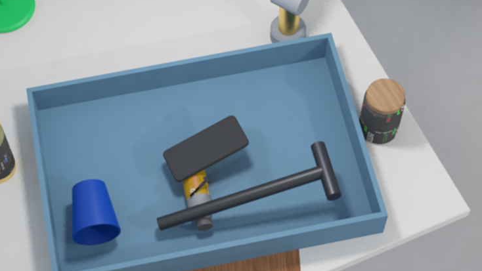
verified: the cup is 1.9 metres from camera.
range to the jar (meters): 1.9
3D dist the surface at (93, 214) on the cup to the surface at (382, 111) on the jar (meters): 0.5
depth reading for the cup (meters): 1.9
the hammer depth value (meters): 1.9
